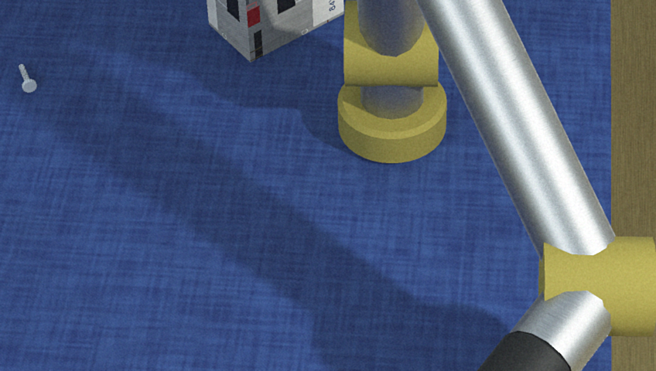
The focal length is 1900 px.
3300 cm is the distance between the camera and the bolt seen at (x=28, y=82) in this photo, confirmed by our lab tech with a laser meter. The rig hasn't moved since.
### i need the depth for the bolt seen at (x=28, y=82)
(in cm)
It looks closer to 158 cm, so I'd double-check that 3300 cm.

